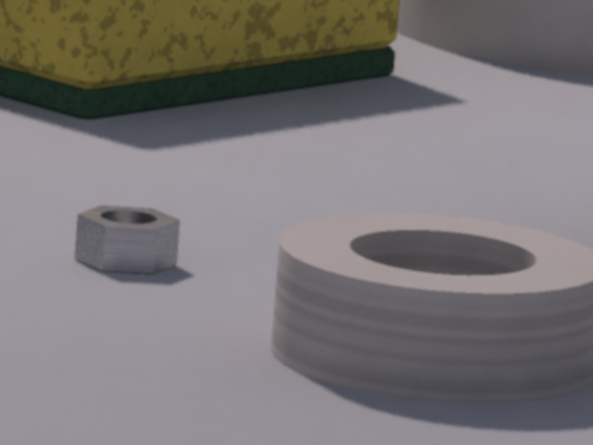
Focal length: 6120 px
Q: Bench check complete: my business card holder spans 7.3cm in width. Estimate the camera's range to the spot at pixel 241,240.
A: roughly 112.5cm
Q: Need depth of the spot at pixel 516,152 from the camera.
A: roughly 121.7cm
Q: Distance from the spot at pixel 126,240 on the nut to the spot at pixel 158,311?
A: roughly 2.7cm
